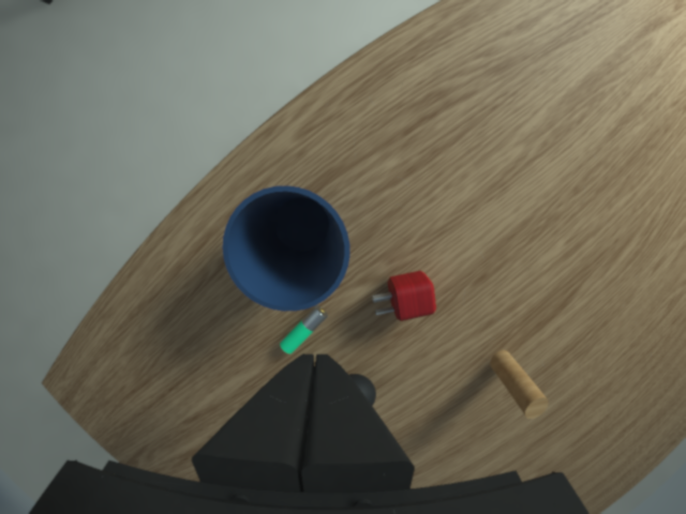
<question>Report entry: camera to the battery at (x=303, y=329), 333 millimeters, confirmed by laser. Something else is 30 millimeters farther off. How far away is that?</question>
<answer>363 millimeters.</answer>
